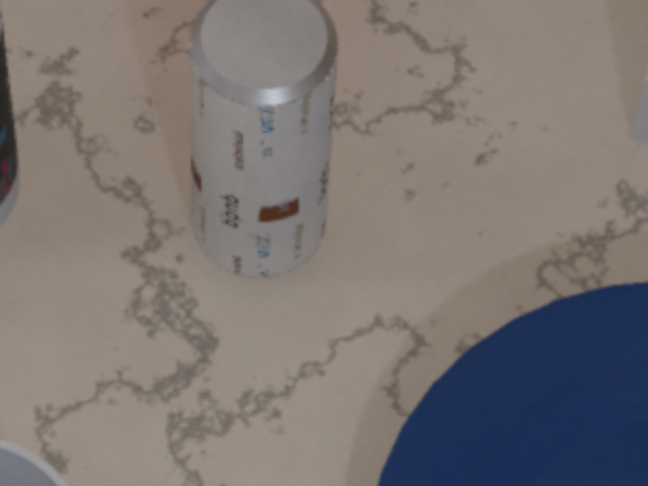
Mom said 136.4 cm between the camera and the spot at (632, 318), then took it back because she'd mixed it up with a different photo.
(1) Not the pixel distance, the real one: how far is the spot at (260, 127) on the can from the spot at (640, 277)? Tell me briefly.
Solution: Just about 19 cm.
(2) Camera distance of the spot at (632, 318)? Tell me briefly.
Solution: Around 109 cm.
